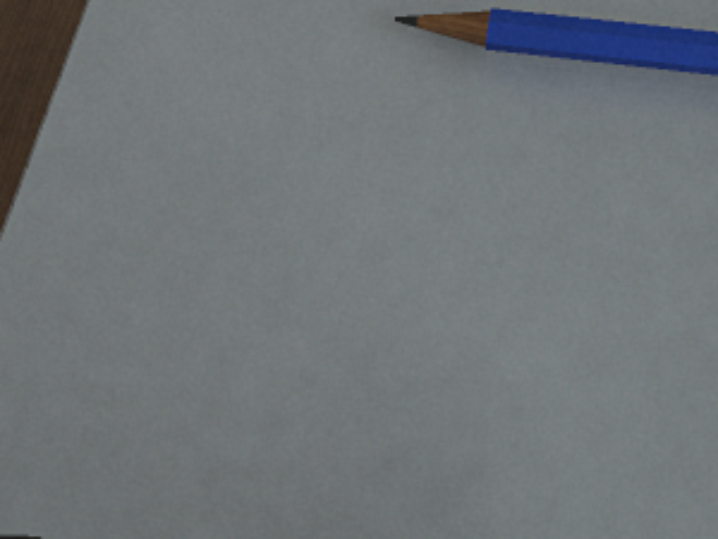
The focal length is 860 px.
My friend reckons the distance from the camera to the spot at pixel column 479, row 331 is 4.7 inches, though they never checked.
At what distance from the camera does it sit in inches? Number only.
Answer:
6.7
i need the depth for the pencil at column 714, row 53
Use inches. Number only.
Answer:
7.8
